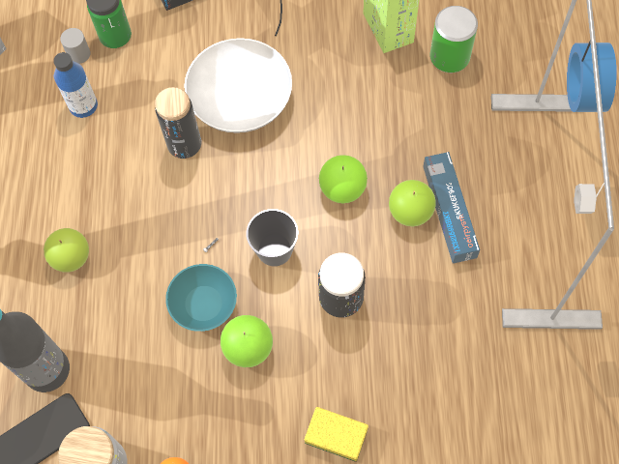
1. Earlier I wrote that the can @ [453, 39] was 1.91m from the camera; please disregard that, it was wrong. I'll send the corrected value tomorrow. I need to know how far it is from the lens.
Roughly 1.73m.
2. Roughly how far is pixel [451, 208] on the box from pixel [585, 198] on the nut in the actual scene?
Roughly 0.35m.
